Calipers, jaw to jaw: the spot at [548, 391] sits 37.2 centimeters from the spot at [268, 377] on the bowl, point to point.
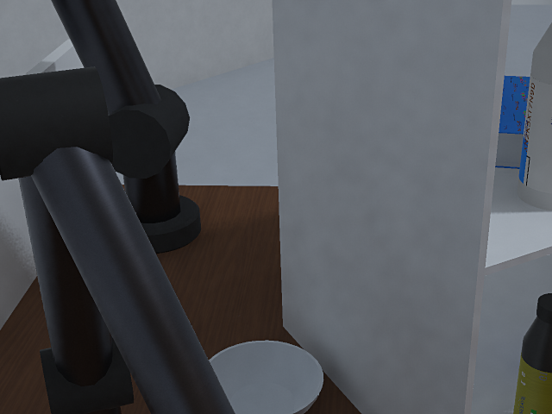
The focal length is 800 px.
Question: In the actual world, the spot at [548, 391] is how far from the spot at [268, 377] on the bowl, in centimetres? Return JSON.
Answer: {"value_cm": 37.2}

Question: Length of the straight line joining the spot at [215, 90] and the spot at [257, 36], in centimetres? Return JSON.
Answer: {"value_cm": 65.2}

